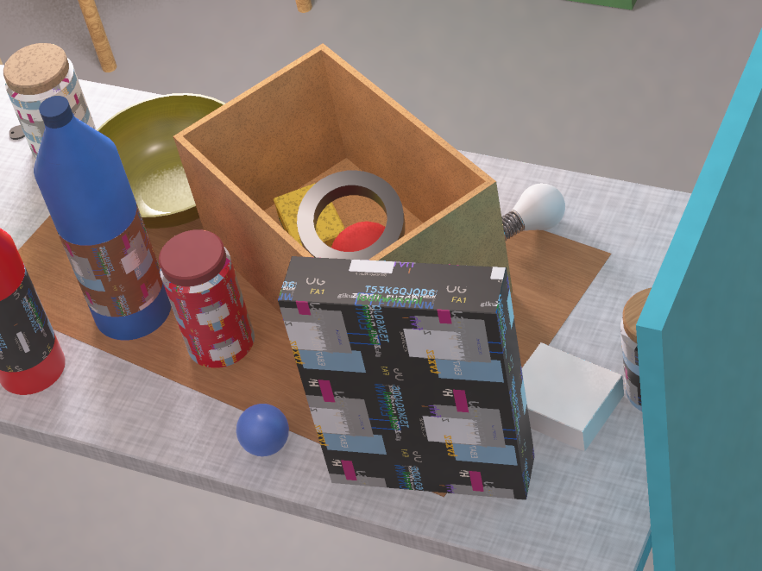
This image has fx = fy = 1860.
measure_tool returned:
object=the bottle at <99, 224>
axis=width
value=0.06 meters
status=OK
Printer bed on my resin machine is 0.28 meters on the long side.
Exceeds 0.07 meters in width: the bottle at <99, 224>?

No

